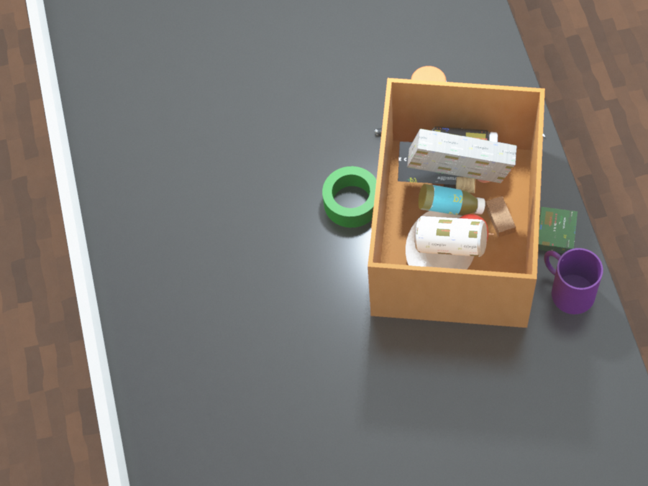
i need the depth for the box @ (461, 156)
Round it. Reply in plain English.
The distance from the camera to the box @ (461, 156) is 2.4 meters.
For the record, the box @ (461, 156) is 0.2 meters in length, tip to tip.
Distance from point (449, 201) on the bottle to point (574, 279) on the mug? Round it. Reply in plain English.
From point (574, 279) on the mug to point (449, 201) on the bottle it is 0.3 meters.
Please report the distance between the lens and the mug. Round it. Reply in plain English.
Seen from the camera, the mug lies at a depth of 2.7 meters.
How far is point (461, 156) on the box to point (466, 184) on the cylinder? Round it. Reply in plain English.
The 3D distance between point (461, 156) on the box and point (466, 184) on the cylinder comes to 0.1 meters.
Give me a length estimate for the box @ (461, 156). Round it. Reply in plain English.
The span of the box @ (461, 156) along its longest direction is 0.2 meters.
